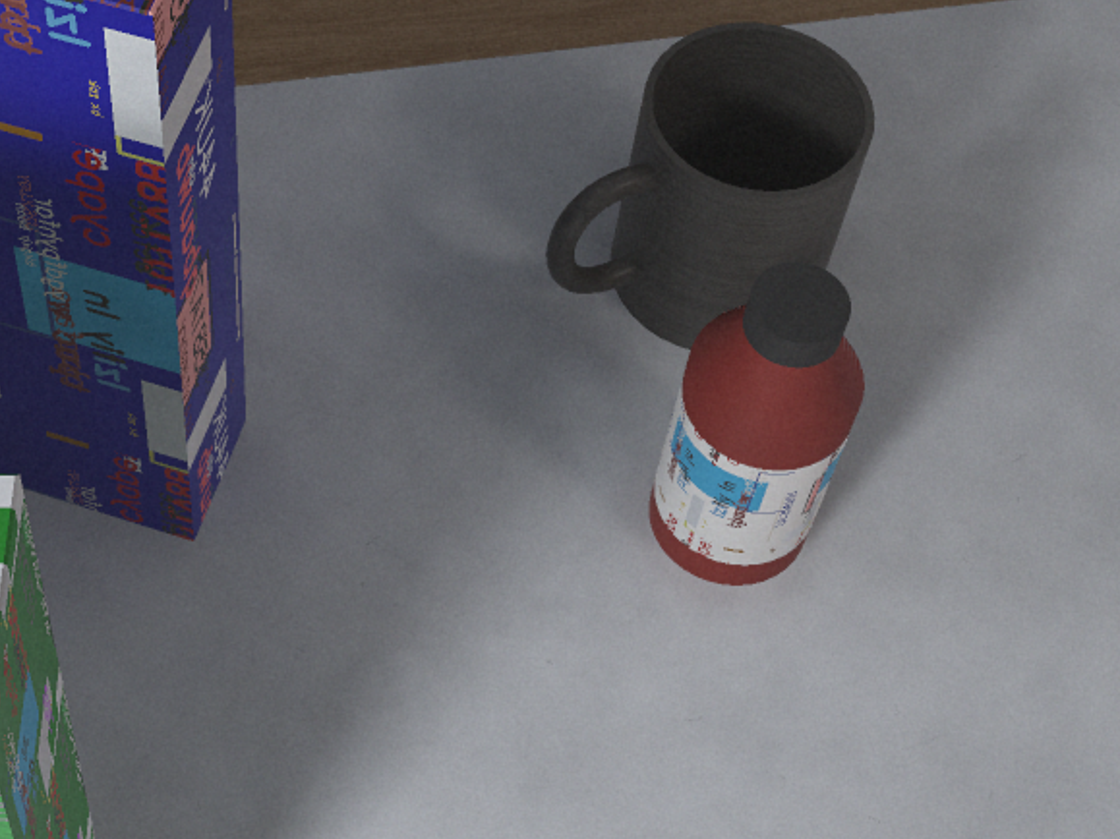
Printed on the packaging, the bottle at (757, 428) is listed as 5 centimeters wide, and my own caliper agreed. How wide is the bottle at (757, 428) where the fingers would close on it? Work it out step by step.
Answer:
Real size = 5.0 cm (from the question)
Answer: 5.0 cm
